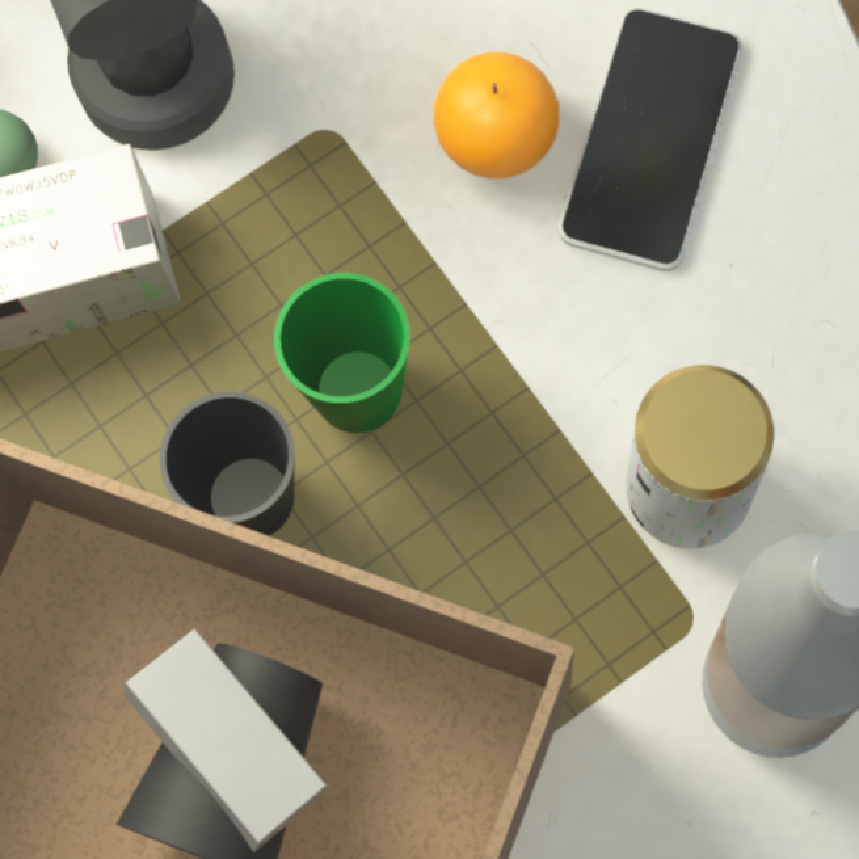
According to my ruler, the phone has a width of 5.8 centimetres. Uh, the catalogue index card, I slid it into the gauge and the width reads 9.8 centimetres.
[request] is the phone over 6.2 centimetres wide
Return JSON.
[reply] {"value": false}
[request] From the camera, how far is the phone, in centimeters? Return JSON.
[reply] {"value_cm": 103.1}
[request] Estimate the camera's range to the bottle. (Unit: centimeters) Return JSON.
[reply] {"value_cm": 77.6}
